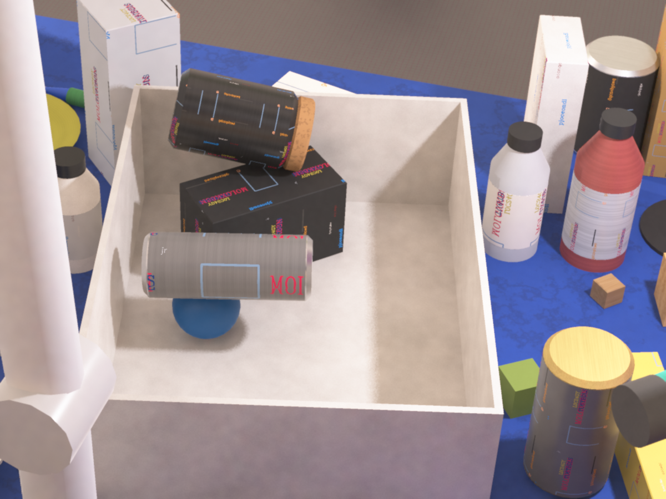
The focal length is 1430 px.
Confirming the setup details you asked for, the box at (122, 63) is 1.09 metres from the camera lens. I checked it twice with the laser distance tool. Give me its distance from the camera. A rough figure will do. 1.09 metres
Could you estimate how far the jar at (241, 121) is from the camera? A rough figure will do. approx. 1.03 metres
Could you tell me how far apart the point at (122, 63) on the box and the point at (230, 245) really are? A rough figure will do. approx. 0.21 metres
